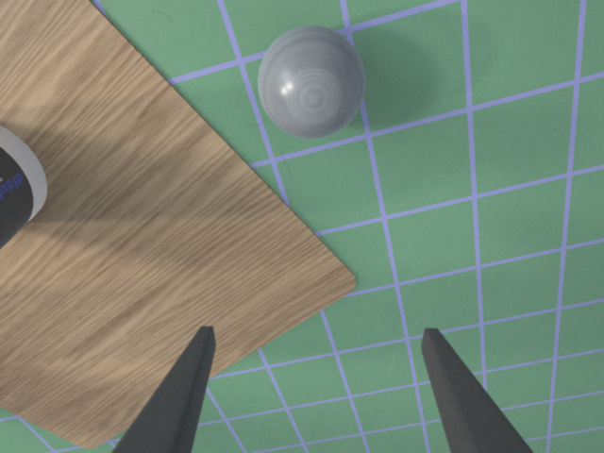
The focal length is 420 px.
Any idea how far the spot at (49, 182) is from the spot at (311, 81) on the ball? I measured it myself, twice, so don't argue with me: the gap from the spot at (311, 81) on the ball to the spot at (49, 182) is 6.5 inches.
6.5 inches
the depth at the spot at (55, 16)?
Approx. 7.6 inches
